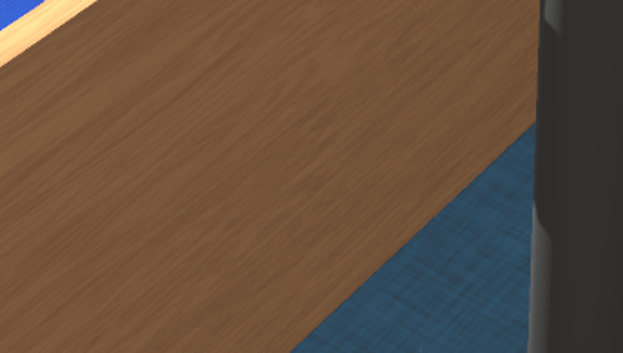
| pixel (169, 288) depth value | 1041 millimetres |
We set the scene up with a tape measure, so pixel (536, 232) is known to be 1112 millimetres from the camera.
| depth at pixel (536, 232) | 1112 millimetres |
